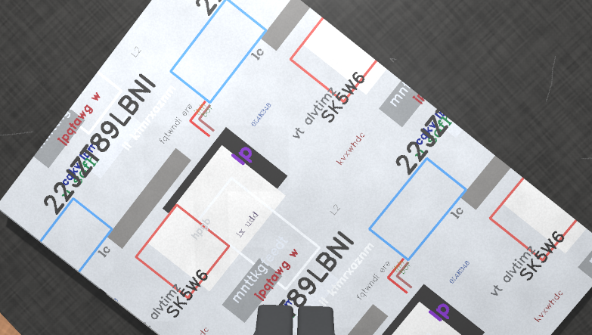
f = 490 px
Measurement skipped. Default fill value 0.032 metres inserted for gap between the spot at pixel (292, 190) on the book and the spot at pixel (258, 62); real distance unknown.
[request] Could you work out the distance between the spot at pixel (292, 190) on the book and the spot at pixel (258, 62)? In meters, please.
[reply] 0.061 m
